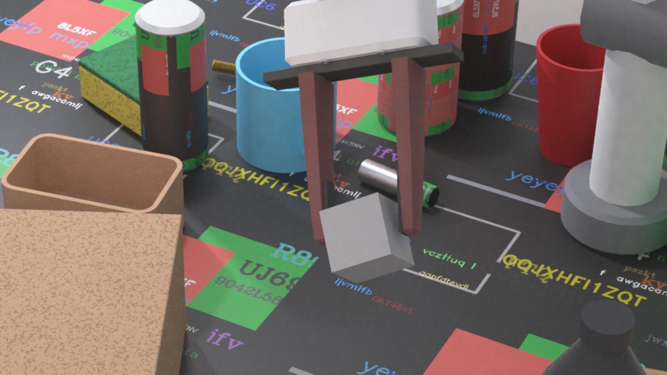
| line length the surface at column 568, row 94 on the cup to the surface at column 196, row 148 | 29.4 centimetres |
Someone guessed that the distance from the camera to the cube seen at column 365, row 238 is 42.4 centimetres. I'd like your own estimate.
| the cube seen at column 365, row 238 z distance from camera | 92.7 centimetres |
